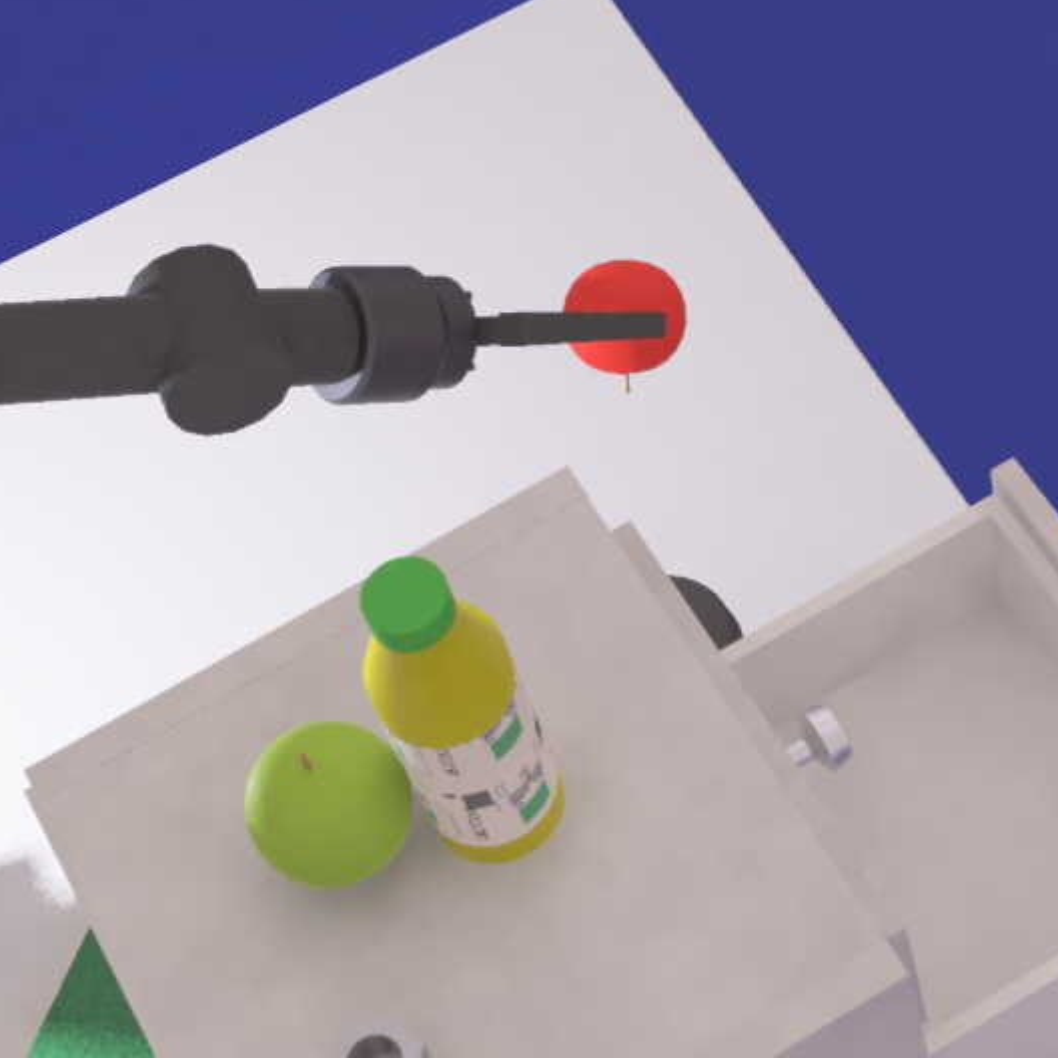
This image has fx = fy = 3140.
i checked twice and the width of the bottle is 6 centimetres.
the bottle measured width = 6 centimetres
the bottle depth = 129.1 centimetres
